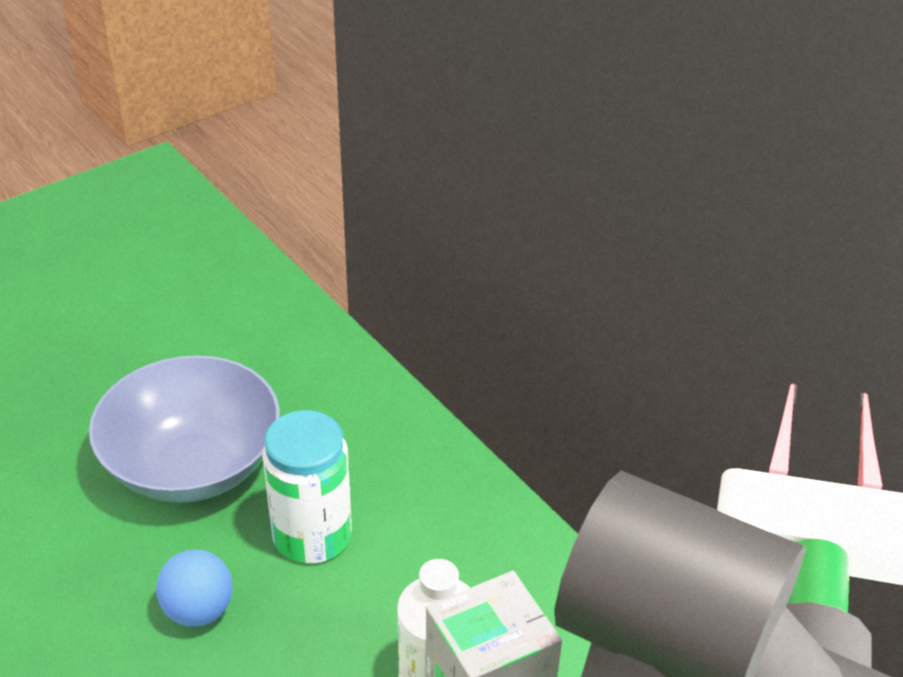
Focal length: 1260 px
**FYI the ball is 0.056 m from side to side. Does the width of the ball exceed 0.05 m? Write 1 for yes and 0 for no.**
1

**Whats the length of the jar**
The true length of the jar, not its pixel size, is 0.124 m.

